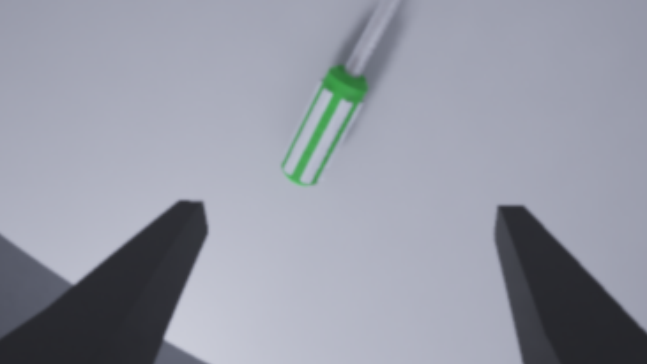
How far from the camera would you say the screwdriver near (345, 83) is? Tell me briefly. It's roughly 238 mm from the lens.
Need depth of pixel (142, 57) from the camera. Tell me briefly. 268 mm or so.
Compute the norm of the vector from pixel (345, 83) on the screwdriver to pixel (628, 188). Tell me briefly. Roughly 170 mm in a straight line.
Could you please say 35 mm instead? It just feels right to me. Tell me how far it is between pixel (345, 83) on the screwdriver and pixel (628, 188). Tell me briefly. My estimate is 170 mm.
